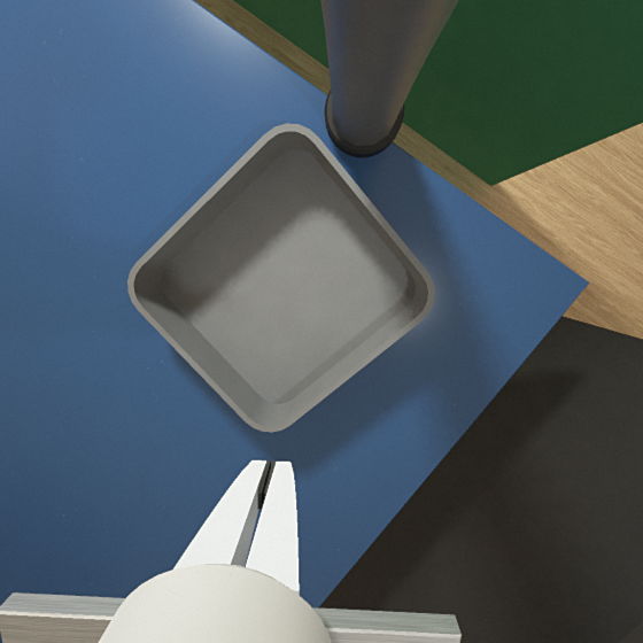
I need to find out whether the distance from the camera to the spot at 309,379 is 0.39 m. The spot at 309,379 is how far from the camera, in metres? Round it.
~0.47 m
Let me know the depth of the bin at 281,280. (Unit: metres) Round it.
~0.45 m
